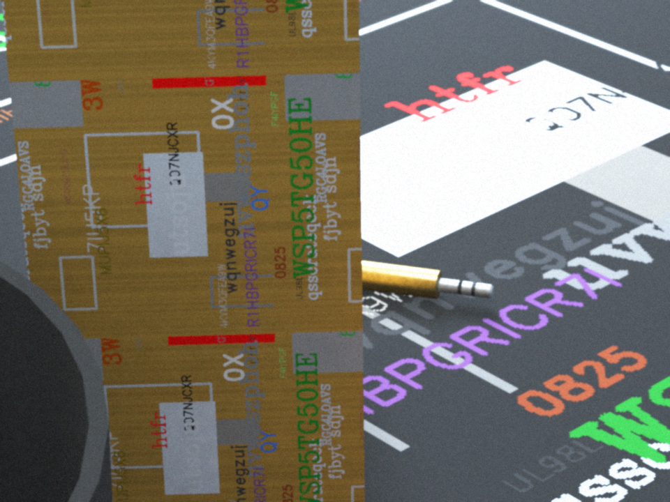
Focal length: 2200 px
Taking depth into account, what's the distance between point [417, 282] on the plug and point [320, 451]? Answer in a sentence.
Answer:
As the crow flies, point [417, 282] on the plug to point [320, 451] is 11.9 centimetres.
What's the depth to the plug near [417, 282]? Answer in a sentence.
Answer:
The z-distance from the camera to the plug near [417, 282] is 55.2 centimetres.
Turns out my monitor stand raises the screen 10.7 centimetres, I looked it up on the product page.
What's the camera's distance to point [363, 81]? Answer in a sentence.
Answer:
Relative to the camera, point [363, 81] sits at a depth of 67.3 centimetres.
